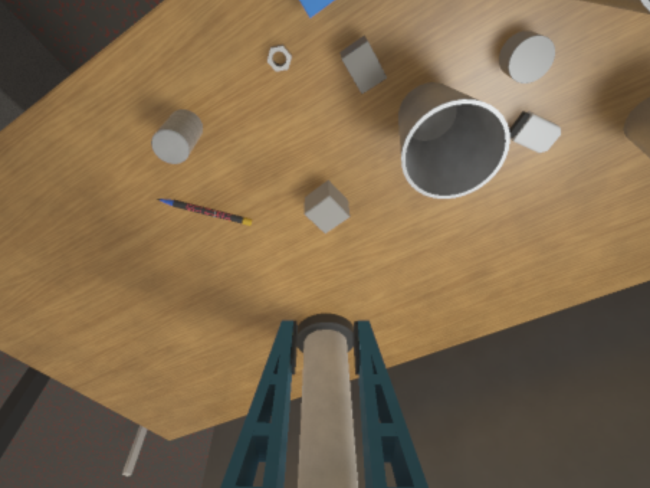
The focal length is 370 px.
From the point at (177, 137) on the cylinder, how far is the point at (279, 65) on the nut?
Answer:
11.1 centimeters
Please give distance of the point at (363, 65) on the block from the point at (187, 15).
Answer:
15.5 centimeters
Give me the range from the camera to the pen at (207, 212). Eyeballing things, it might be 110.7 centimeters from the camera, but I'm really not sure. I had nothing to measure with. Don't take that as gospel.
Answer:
43 centimeters
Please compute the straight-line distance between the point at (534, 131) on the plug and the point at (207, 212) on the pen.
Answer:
35.7 centimeters
